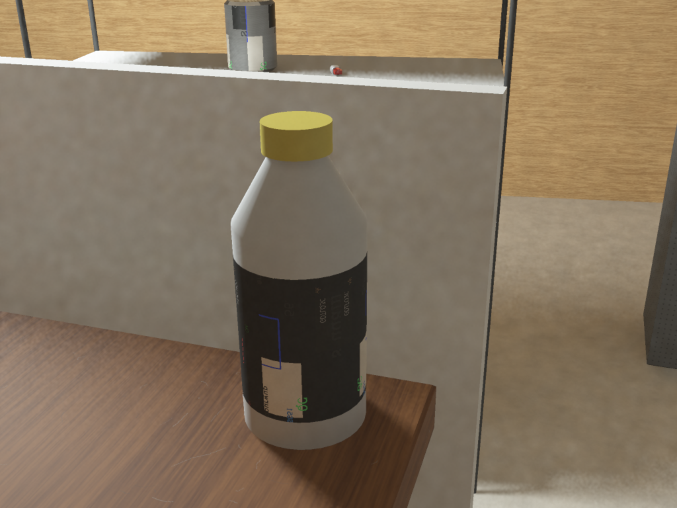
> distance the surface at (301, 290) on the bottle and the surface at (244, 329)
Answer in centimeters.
3.9 cm
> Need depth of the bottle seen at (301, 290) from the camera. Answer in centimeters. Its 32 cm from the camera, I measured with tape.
32 cm
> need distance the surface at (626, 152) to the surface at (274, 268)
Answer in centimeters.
273.7 cm
